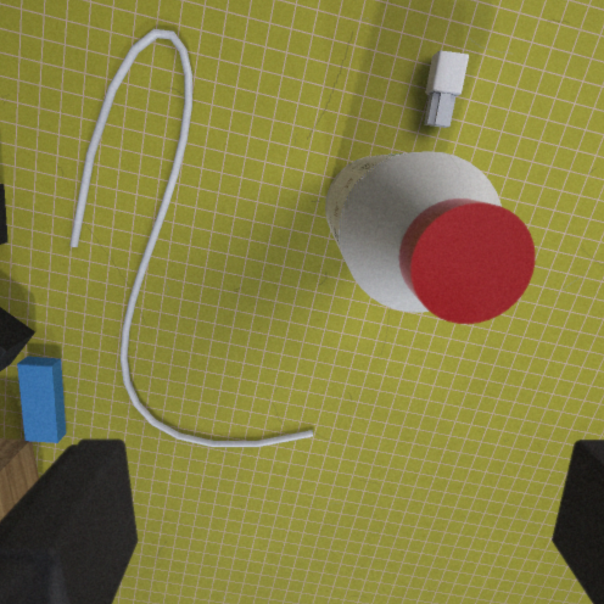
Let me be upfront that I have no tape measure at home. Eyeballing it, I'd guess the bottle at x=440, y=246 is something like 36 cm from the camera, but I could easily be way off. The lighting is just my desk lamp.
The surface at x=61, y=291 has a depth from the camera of 26 cm.
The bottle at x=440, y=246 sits 10 cm from the camera.
